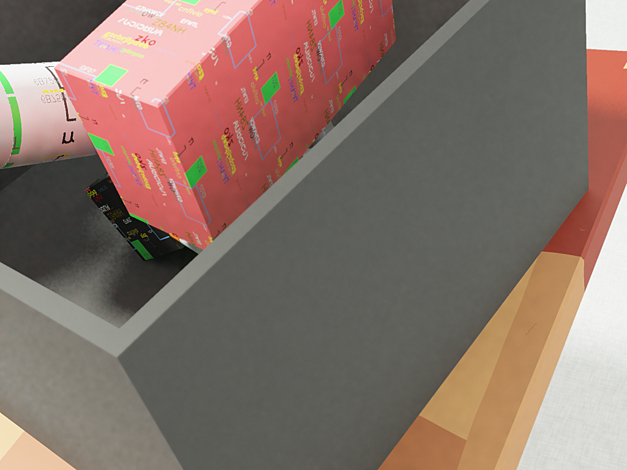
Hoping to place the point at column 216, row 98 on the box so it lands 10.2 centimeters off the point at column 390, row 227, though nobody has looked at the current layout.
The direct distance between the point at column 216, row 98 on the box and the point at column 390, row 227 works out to 8.9 centimeters.
